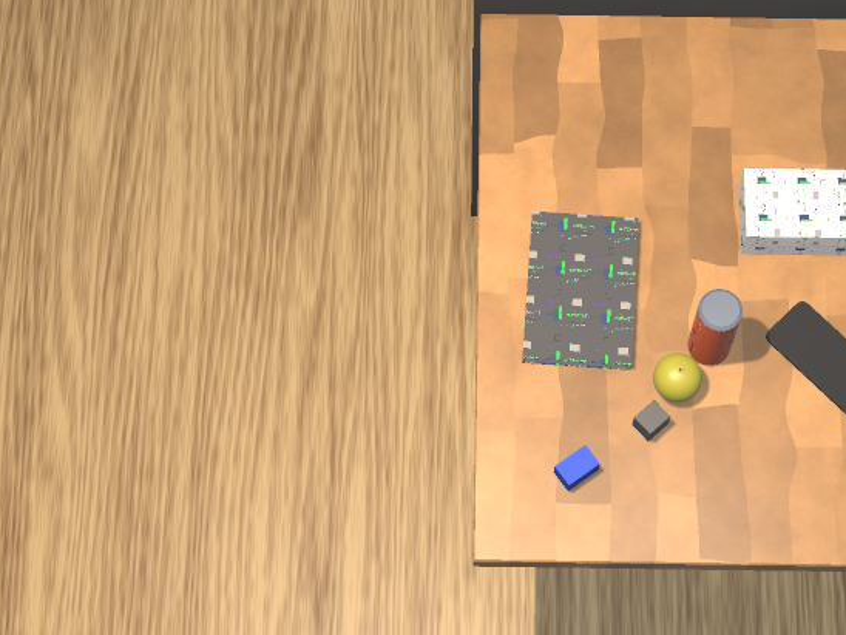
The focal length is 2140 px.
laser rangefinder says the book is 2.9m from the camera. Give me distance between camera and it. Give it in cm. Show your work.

Depth ≈ 290.0 cm (as stated)
There's nothing to calculate: the depth is 290.0 cm.
